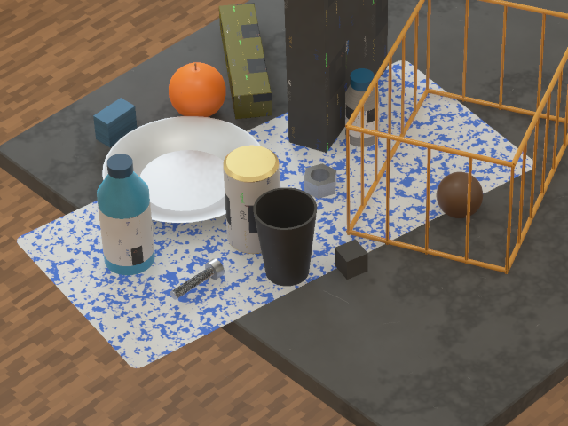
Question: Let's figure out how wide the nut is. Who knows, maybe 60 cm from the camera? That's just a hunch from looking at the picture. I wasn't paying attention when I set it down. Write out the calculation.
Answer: Depth ≈ 256.6 cm
Edge pixels: (303, 181), (335, 181)
Apparent span = 335 − 303 = 32 px
Focal length ≈ 2080 px
True span = depth × apparent span ÷ focal length = 256.6 × 32 ÷ 2080 = 3.9 cm
